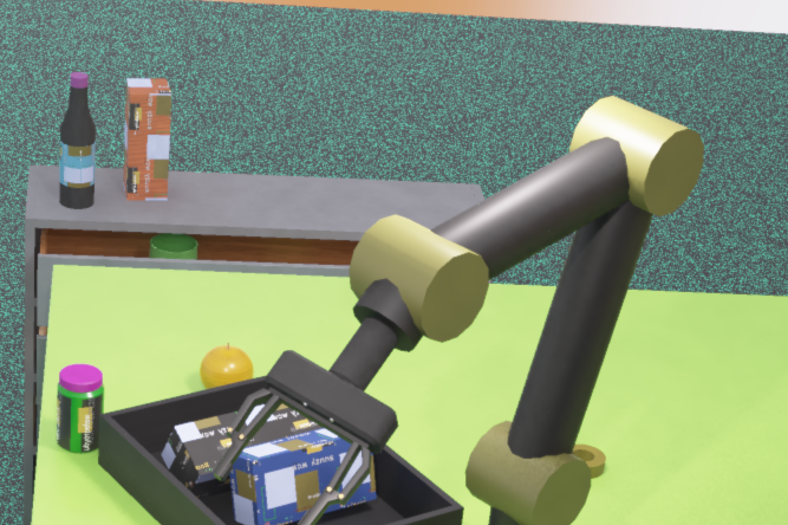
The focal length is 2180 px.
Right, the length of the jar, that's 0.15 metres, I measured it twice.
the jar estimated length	0.15 metres
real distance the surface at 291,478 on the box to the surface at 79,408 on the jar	0.4 metres
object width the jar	0.08 metres
